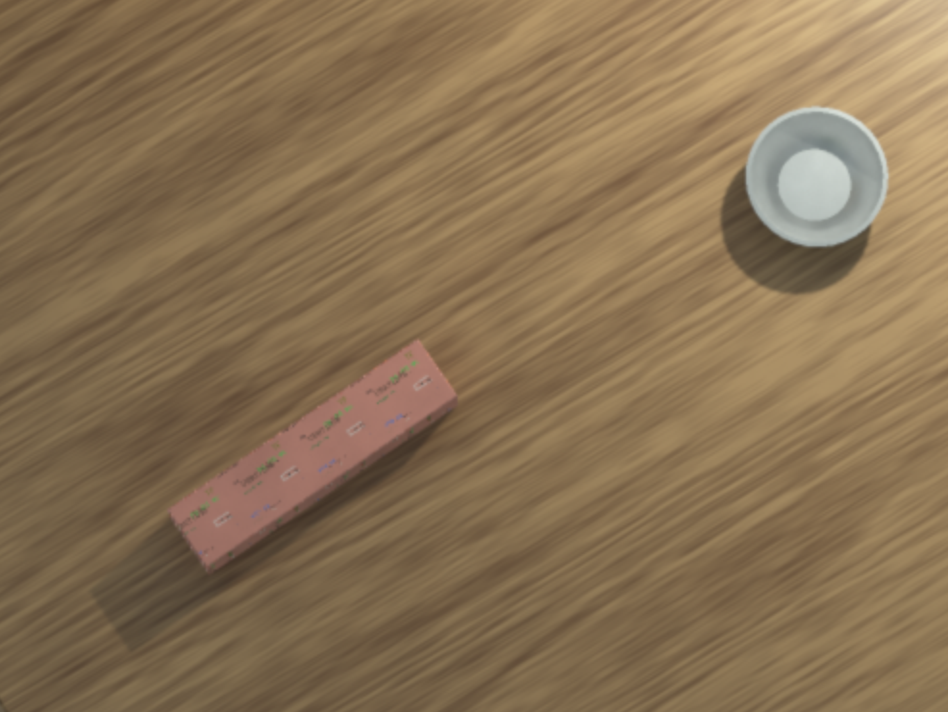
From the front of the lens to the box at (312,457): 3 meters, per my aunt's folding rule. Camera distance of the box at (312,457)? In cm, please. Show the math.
Distance from the camera: about 300.0 cm, as given
So the depth is 300.0 cm.
